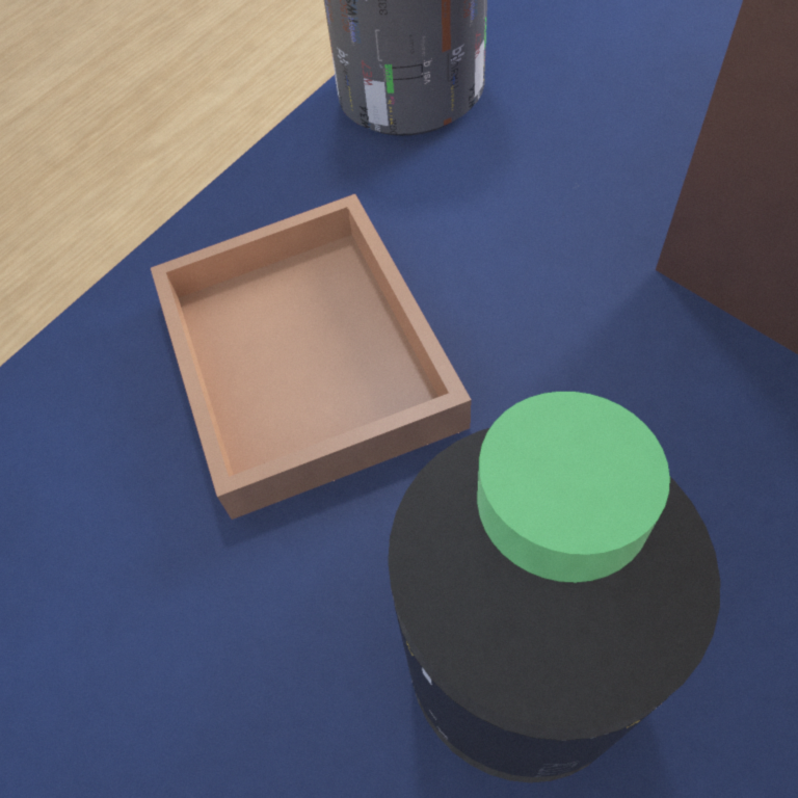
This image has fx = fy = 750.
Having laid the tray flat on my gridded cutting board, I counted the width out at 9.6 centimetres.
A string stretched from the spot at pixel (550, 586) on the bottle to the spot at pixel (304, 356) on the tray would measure 19.3 centimetres.
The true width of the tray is 9.6 centimetres.
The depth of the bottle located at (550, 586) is 13.1 centimetres.
